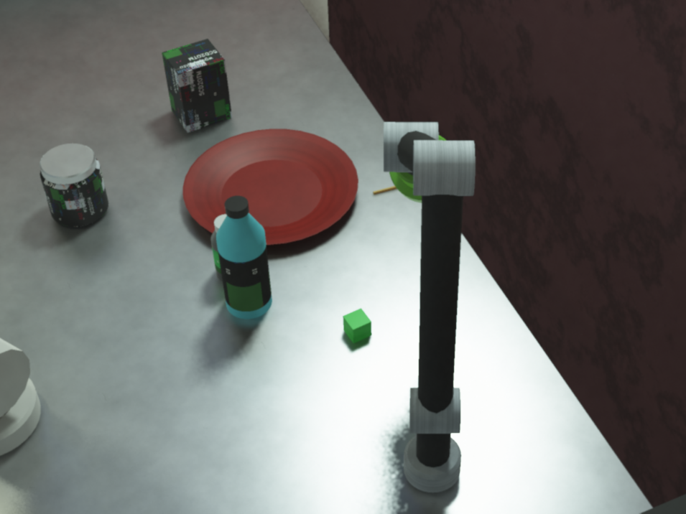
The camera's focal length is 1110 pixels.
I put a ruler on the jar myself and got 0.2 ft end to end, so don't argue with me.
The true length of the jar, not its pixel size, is 0.2 ft.
